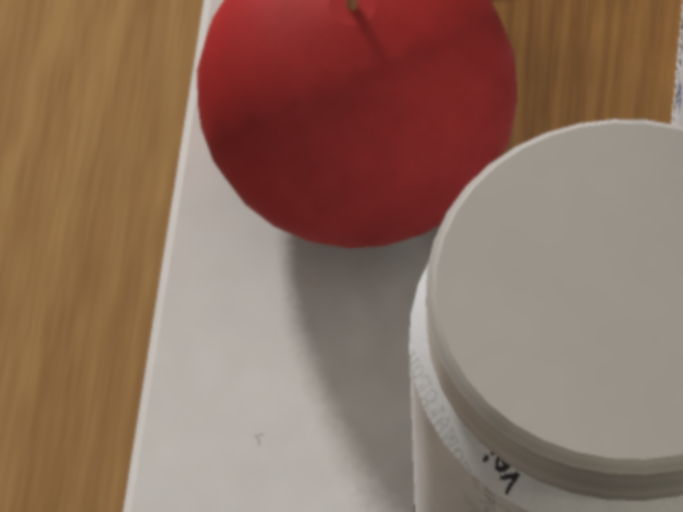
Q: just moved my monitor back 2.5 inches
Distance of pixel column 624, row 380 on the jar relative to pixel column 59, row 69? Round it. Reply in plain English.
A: The direct distance between pixel column 624, row 380 on the jar and pixel column 59, row 69 works out to 39 inches.
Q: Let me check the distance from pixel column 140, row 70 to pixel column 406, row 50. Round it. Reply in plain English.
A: The straight-line distance between pixel column 140, row 70 and pixel column 406, row 50 is 34 inches.
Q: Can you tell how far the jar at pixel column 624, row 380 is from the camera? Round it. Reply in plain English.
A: Measured from the camera, the jar at pixel column 624, row 380 is 23 inches away.
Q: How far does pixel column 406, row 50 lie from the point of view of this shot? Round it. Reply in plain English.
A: Pixel column 406, row 50 has a depth from the camera of 28 inches.
